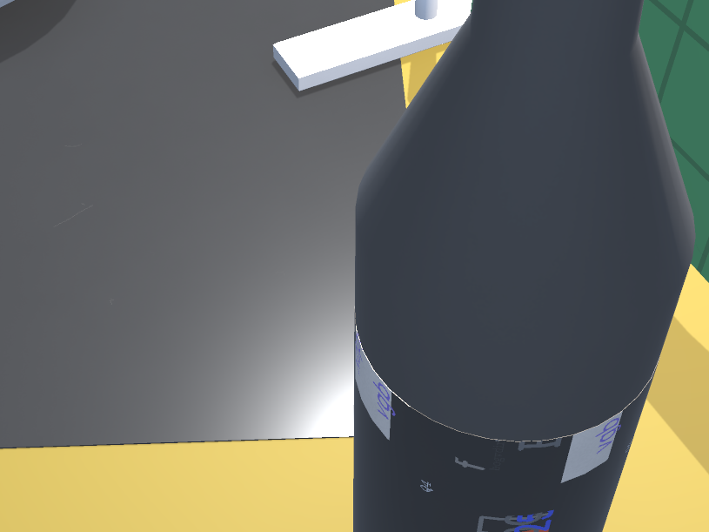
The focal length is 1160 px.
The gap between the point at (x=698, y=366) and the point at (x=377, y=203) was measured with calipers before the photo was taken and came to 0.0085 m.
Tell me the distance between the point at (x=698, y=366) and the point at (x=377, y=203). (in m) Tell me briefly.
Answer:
Roughly 0.257 m. The 0.0085 m figure must have the wrong number or unit.
